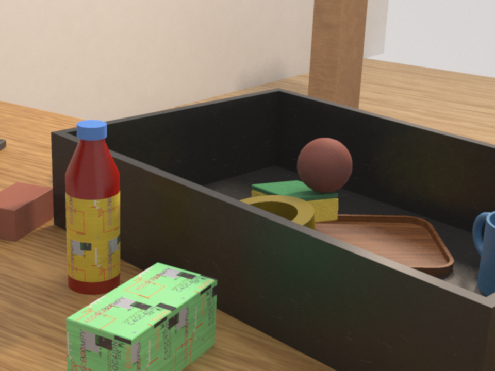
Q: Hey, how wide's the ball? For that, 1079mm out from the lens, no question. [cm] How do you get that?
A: Depth ≈ 107.9 cm (given)
Endpoints: (297, 165), (351, 165)
Size in pixels = 351 − 297 = 54 px
Focal length ≈ 900 px
Actual size = depth × size in pixels / focal length = 107.9 × 54 / 900 = 6.5 cm
